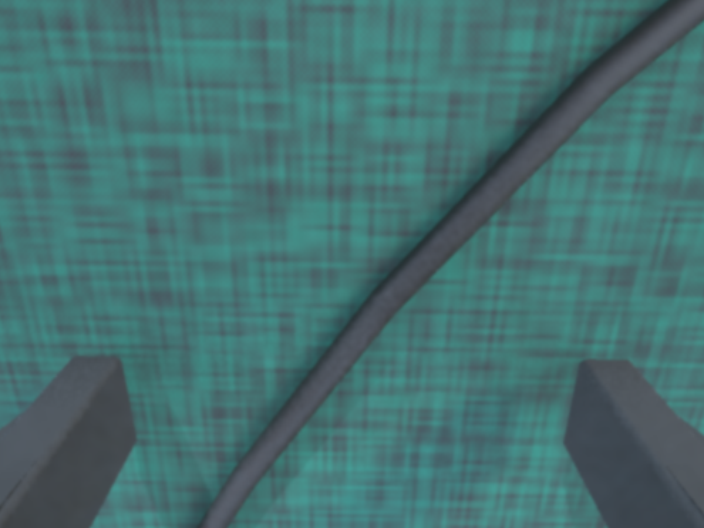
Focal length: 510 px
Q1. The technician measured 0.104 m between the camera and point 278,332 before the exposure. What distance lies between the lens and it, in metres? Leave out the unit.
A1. 0.104

